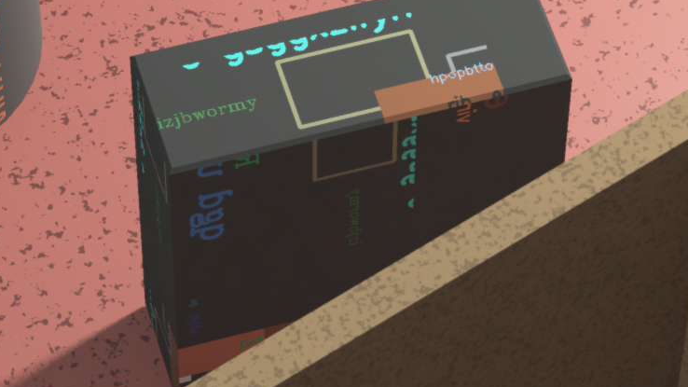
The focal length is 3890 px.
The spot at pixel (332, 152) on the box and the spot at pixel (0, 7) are 9.5 centimetres apart.
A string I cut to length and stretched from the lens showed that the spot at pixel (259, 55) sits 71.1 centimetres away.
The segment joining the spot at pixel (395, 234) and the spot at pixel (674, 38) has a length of 11.1 centimetres.
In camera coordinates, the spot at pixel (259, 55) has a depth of 71.1 centimetres.
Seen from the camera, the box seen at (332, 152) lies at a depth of 70.6 centimetres.
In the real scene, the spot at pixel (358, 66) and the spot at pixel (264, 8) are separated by 11.6 centimetres, point to point.
